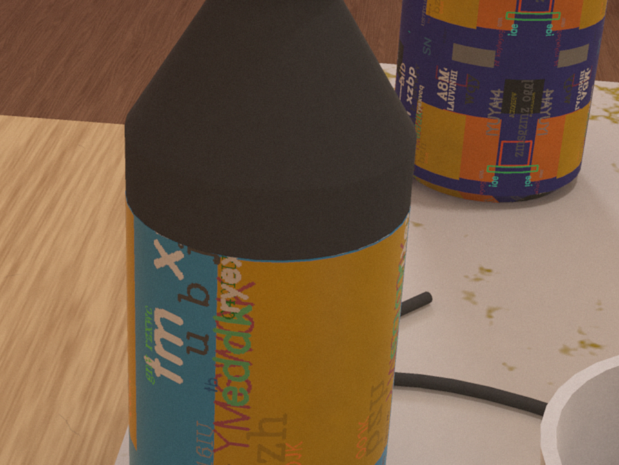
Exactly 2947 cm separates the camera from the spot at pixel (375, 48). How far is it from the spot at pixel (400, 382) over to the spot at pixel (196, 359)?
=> ~136 millimeters
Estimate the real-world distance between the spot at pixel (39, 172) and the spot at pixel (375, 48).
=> Looks like 2424 millimeters.
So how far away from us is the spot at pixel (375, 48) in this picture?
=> It looks closer to 2947 millimeters, so I'd double-check that 2947 cm.
